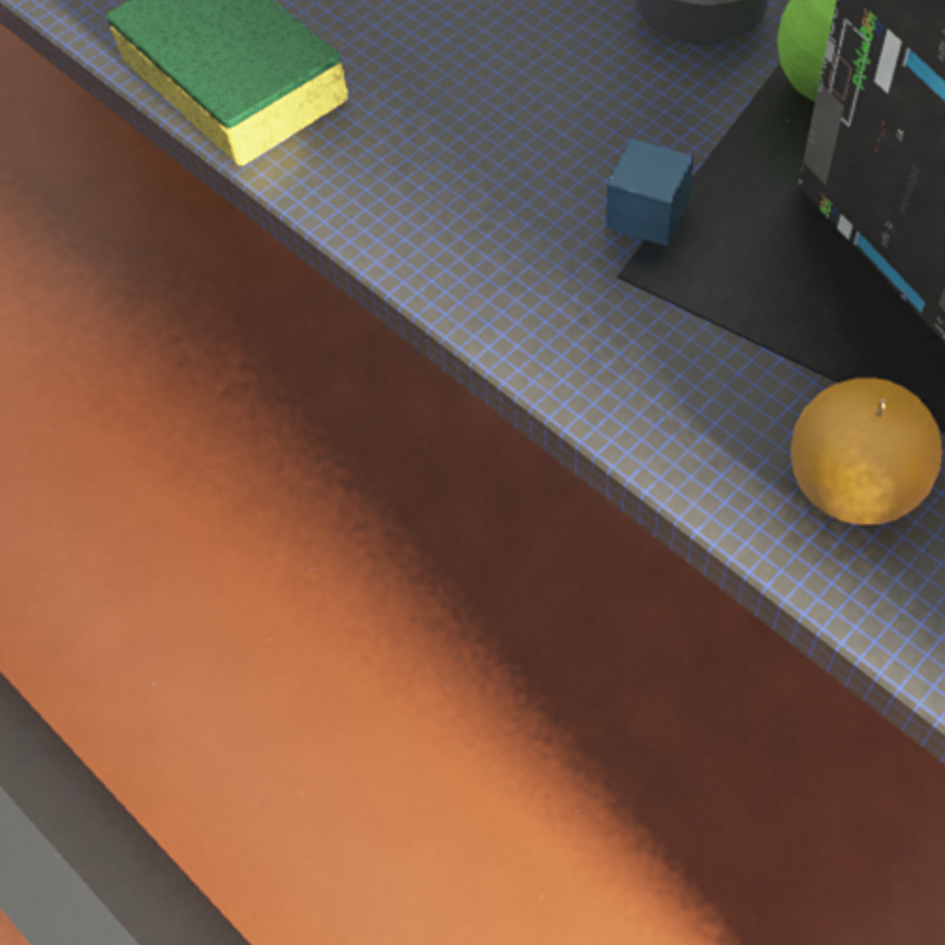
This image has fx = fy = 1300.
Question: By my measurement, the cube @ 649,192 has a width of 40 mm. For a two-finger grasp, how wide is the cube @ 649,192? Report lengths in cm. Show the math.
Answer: Actual size = 4.0 cm (from the question)
There's nothing to calculate: the width is 4.0 cm.
